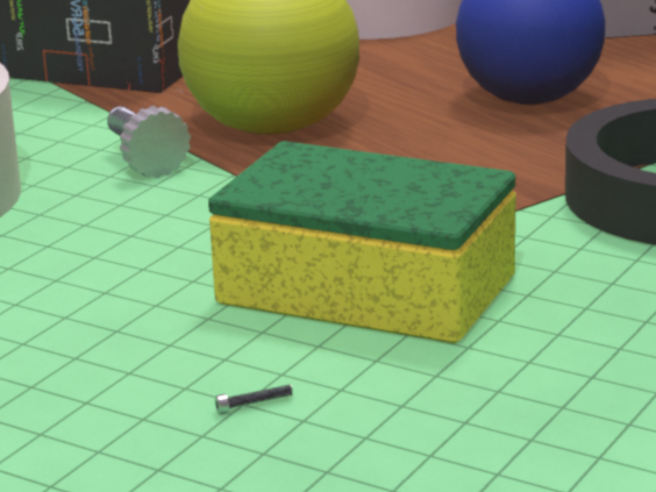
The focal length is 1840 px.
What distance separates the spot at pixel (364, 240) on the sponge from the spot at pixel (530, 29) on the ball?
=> Straight line: 0.206 metres.
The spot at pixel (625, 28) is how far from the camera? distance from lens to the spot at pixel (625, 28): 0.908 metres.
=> It's 0.908 metres away.
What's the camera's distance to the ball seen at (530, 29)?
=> Depth: 0.784 metres.
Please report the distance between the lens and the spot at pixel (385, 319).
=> That's 0.622 metres.
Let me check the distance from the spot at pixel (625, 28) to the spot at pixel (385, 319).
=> Straight line: 0.34 metres.
